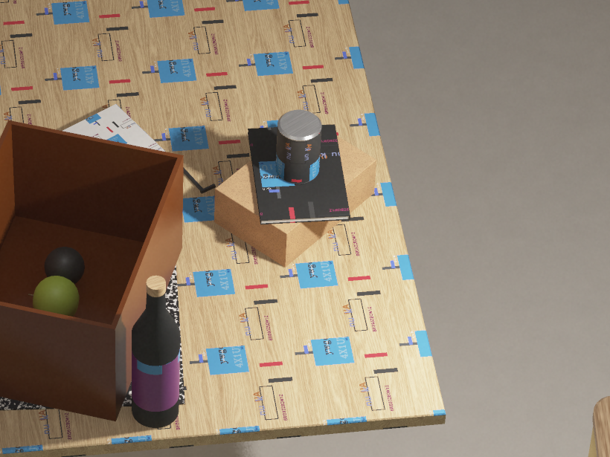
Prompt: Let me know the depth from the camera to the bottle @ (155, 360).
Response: Seen from the camera, the bottle @ (155, 360) lies at a depth of 4.86 meters.

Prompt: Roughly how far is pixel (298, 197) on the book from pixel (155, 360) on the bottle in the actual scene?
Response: The distance from pixel (298, 197) on the book to pixel (155, 360) on the bottle is 0.5 meters.

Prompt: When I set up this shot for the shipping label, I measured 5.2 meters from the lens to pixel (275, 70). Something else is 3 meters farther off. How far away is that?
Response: That comes to 8.2 meters.

